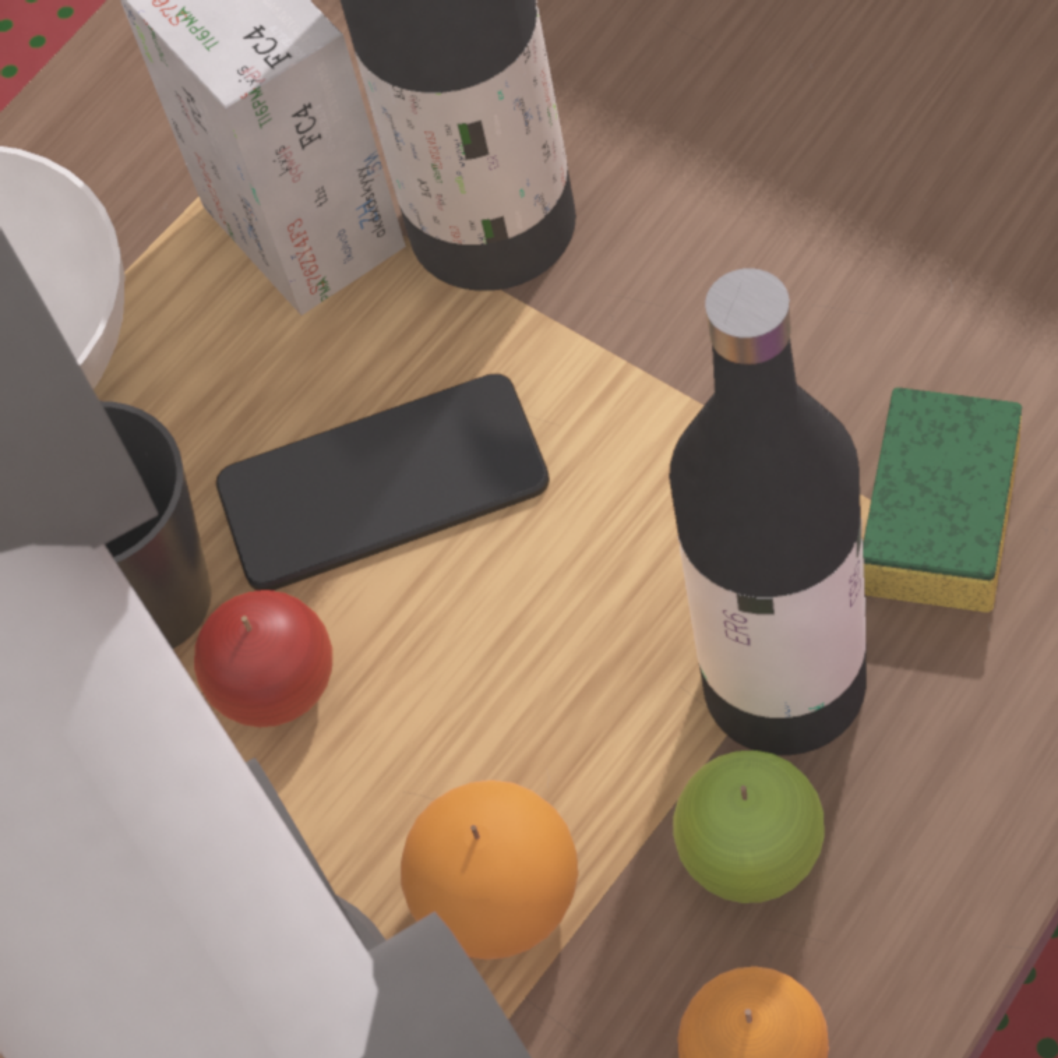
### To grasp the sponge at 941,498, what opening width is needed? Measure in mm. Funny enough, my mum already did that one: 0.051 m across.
51 mm

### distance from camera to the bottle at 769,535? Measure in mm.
789 mm

